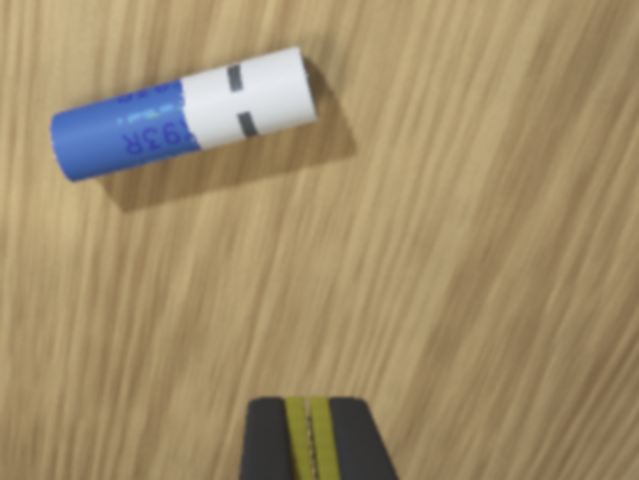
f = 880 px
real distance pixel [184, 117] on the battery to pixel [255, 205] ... 34 mm.
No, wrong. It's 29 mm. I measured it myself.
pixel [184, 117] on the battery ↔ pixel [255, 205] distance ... 29 mm.
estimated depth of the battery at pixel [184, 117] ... 135 mm.
